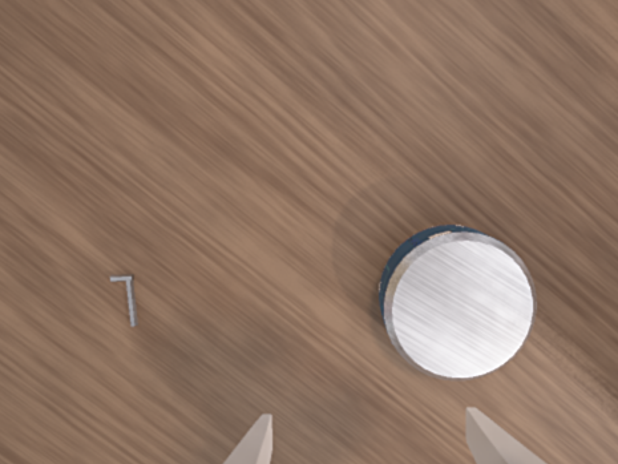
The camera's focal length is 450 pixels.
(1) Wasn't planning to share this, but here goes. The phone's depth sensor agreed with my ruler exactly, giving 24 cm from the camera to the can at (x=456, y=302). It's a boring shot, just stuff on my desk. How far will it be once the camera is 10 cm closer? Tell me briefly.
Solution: Going by the figure you gave, it's 14 cm.
